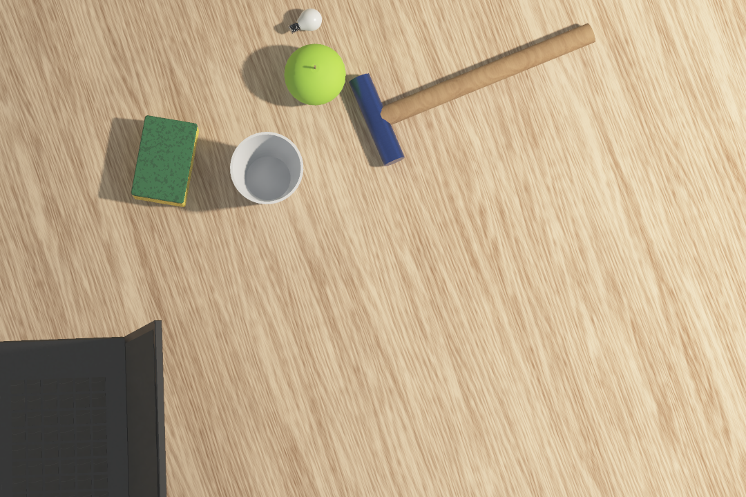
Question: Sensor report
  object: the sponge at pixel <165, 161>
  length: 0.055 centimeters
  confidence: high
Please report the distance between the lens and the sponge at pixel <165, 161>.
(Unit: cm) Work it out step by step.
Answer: 0.055 centimeters can't be right, so I'll go by the picture.
True span: about 10.0 cm
Opposite edges: (157, 202), (172, 119)
Apparent span = sqrt((172 - 157)^2 + (202 - 119)^2) = 84 px
Focal length: about 1720 px
Depth = focal length * true span / apparent span = 1720 * 10.0 / 84 = 204.8 cm
